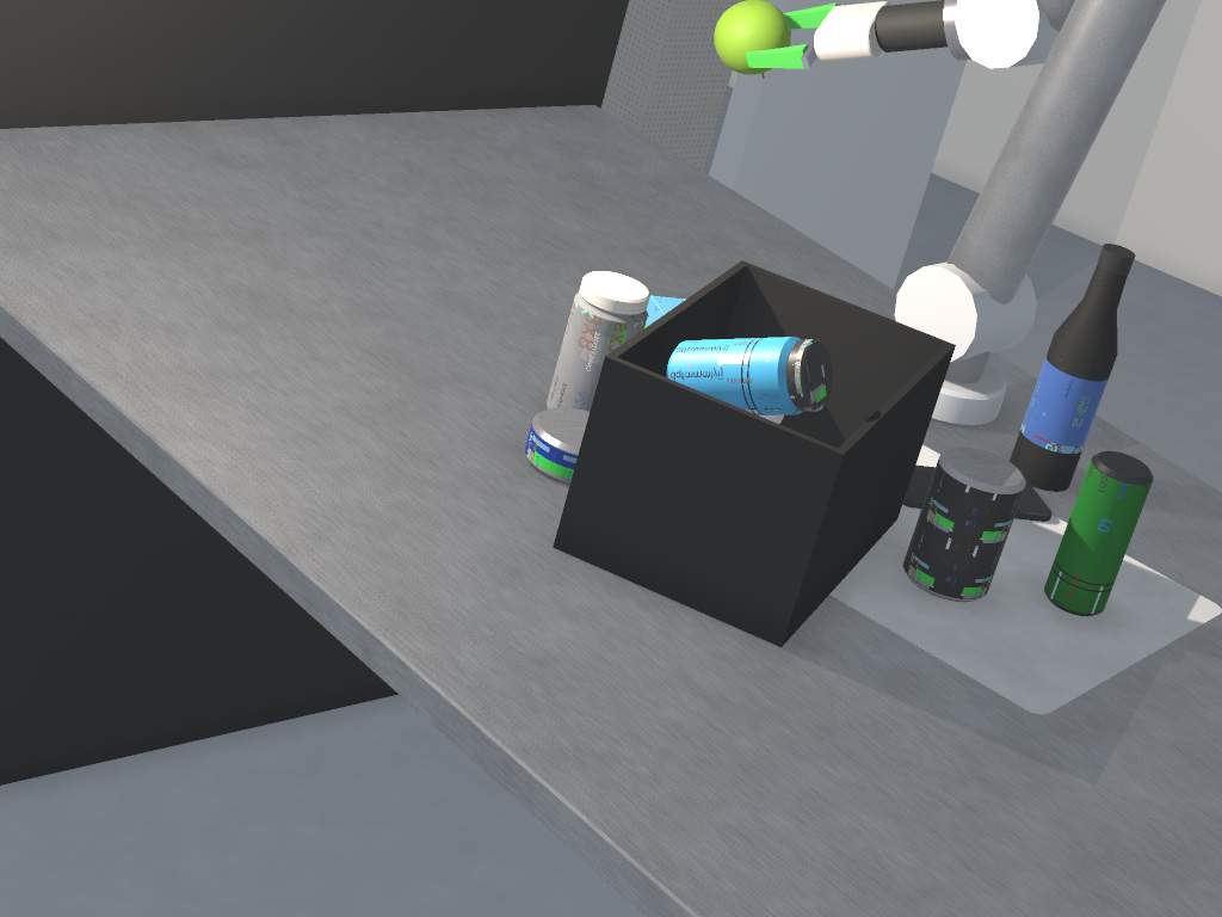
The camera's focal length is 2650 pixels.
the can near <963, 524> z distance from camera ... 215 centimetres
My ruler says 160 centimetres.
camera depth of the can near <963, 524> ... 160 centimetres
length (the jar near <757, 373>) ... 10 centimetres
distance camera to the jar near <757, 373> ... 151 centimetres
